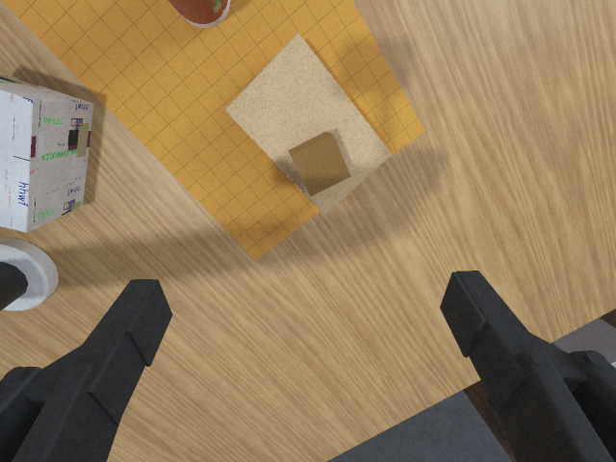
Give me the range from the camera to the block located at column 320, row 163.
267 mm
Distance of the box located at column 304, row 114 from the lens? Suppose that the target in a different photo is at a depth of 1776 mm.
289 mm
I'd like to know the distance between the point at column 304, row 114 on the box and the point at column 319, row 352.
353 mm
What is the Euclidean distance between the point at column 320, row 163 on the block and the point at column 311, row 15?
165 mm
